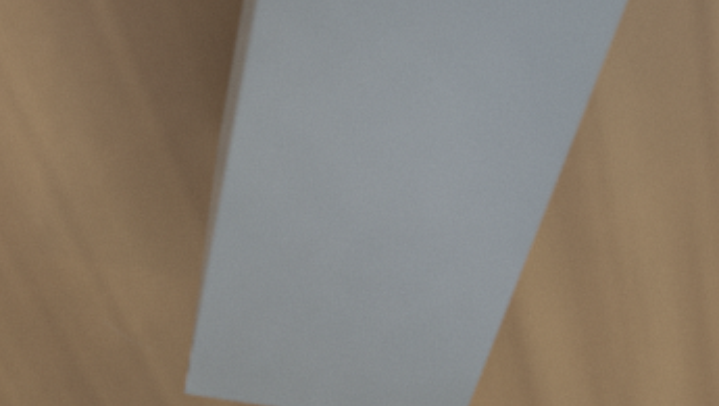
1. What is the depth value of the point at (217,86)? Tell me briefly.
Close to 14 cm.
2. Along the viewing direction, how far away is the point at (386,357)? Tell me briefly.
Around 11 cm.
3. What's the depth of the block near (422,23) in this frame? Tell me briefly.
It's about 9 cm away.
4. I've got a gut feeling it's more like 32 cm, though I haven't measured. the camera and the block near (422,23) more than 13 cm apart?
No.
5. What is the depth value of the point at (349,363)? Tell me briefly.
Maybe 11 cm.
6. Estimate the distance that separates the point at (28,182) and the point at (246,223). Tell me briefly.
About 6 cm.
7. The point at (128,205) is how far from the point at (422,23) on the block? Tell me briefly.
It's about 7 cm.
